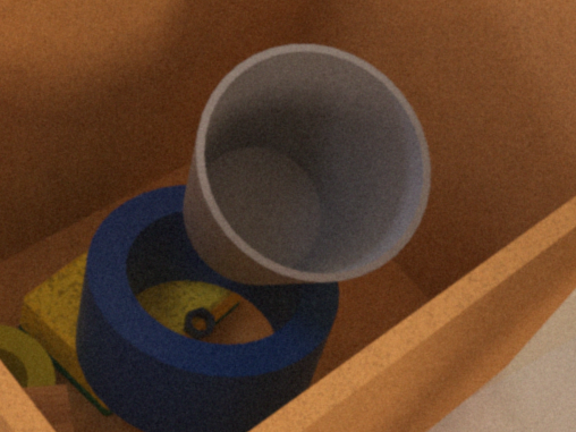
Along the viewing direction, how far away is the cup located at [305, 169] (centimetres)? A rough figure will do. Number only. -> 51
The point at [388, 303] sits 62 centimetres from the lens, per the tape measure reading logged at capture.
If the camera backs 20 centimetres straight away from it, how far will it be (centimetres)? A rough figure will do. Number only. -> 82
